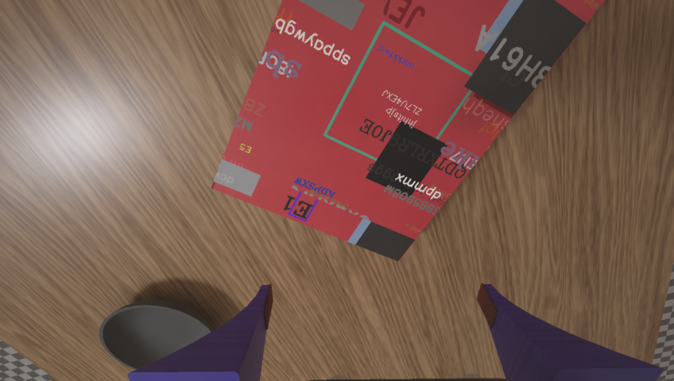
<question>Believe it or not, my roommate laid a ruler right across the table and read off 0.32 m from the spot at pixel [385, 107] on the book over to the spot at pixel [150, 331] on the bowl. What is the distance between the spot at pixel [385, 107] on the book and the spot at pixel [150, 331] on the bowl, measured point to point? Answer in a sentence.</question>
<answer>In the real scene, the spot at pixel [385, 107] on the book and the spot at pixel [150, 331] on the bowl are separated by 0.32 m, point to point.</answer>
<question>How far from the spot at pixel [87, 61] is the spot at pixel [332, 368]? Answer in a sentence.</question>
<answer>Between the spot at pixel [332, 368] and the spot at pixel [87, 61], the distance is 0.37 m.</answer>
